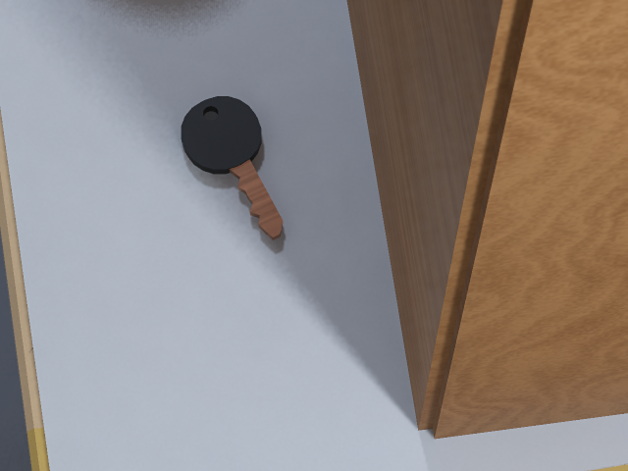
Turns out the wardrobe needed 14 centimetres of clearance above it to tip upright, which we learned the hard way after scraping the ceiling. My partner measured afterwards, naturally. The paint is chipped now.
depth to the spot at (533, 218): 37 centimetres.
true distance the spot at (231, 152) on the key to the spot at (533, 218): 16 centimetres.
